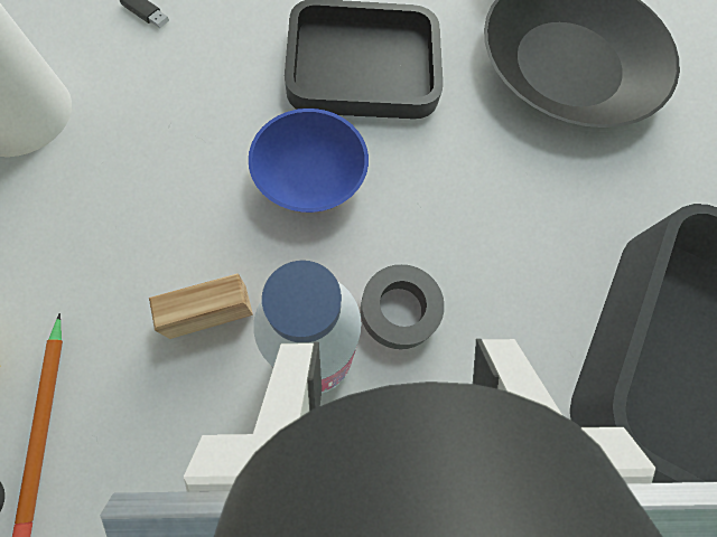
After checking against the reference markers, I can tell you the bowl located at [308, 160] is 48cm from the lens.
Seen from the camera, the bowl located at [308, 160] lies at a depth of 48cm.
